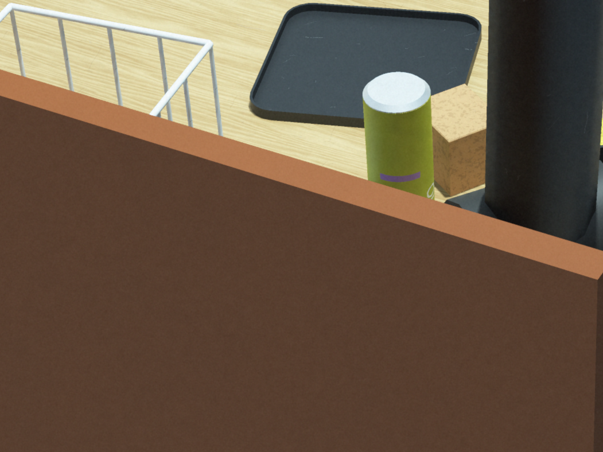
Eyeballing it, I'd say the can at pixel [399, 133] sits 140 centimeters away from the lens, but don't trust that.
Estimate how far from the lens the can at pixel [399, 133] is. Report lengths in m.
Estimated at 1.63 m.
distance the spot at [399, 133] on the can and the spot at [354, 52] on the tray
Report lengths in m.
Approximately 0.3 m.
